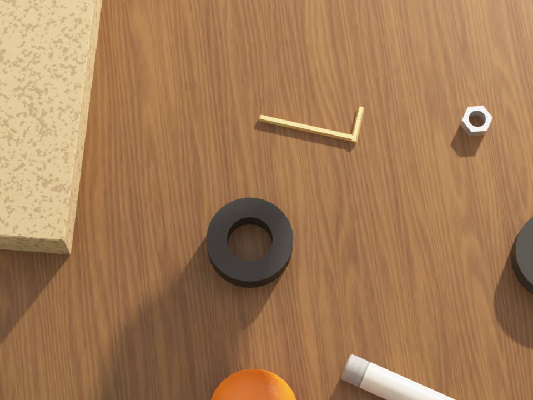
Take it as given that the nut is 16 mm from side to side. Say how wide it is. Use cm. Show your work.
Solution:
Actual size ≈ 1.6 cm (as stated)
Answer: 1.6 cm
